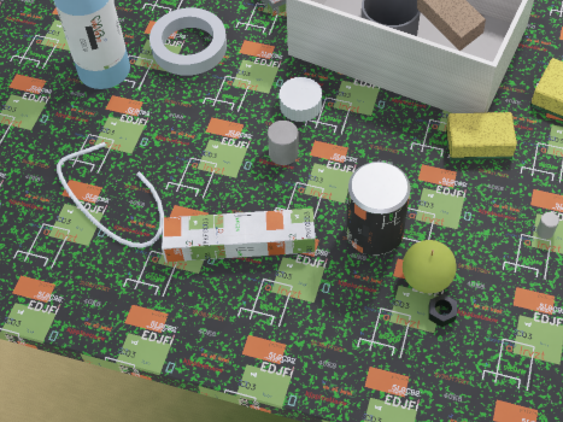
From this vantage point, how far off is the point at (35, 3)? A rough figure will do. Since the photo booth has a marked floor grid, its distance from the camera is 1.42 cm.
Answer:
I think there's been a mix-up: it looks like 1.42 meters, not 1.42 cm.
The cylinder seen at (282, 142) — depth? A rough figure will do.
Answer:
Around 1.21 meters.
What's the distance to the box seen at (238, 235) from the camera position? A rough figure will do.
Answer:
Around 1.15 meters.
